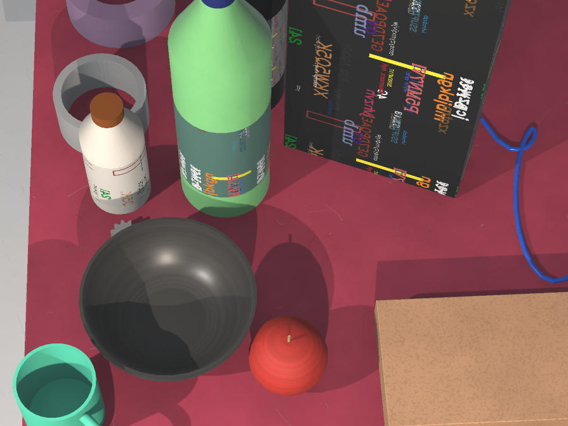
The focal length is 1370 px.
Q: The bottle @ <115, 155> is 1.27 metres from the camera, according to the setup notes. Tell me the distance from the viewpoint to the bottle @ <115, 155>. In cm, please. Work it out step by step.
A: Distance ≈ 127.0 cm, as given
So the depth is 127.0 cm.
